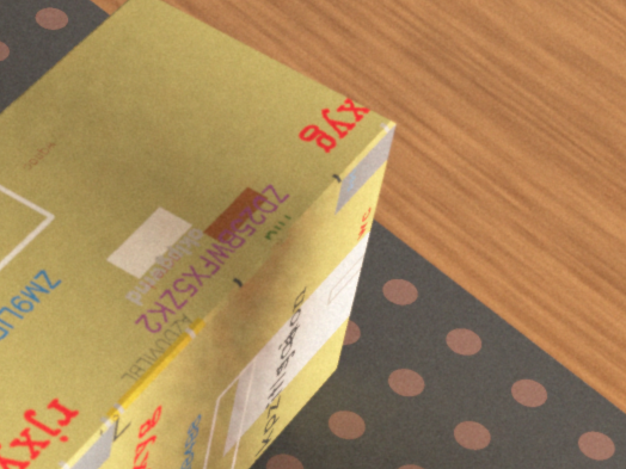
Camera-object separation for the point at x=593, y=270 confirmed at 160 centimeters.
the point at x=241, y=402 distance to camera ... 51 centimeters
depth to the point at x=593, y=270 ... 160 centimeters
